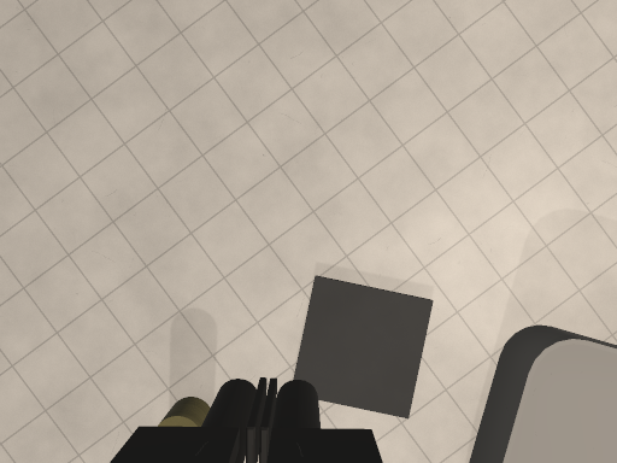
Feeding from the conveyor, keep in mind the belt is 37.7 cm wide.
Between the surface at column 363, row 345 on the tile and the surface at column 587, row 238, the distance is 19.6 cm.
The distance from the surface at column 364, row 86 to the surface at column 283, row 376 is 23.7 cm.
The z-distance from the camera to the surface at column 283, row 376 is 33.8 cm.
